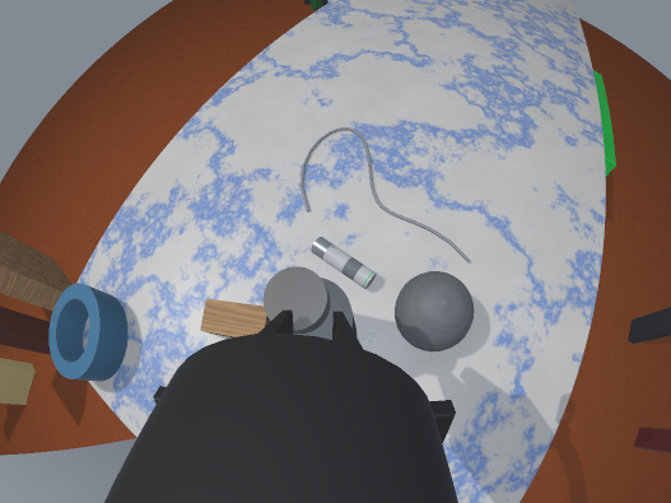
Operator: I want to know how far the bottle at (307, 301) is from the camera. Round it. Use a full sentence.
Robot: Measured from the camera, the bottle at (307, 301) is 13cm away.
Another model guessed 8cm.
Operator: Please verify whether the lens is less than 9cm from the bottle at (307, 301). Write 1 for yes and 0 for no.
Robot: 0
